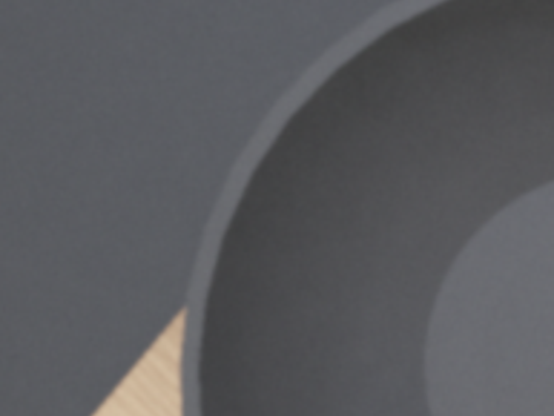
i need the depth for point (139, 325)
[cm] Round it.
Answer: 23
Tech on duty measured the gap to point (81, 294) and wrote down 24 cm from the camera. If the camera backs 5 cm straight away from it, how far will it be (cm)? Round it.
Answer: 29
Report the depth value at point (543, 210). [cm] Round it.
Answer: 20
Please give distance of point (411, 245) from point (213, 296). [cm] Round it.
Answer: 4
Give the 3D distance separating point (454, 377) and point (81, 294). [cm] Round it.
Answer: 8
